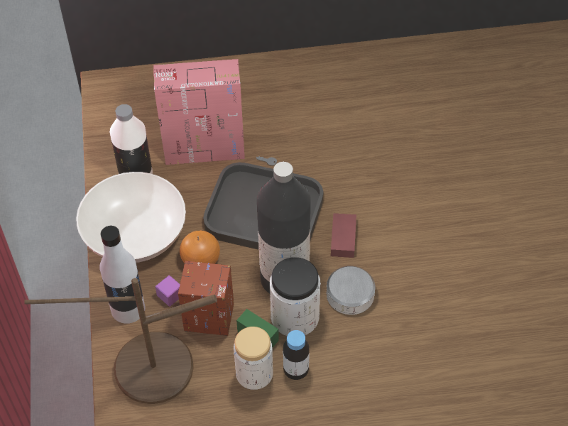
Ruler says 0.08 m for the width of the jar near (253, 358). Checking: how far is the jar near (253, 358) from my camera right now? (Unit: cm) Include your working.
True span = 8.0 cm, as given
Opposite edges: (234, 359), (272, 356)
Apparent span = √((272 - 234)² + (359 - 356)²) = 38 px
Focal length ≈ 1070 px
Distance from the camera = focal length × true span / apparent span = 1070 × 8.0 / 38 = 225.3 cm
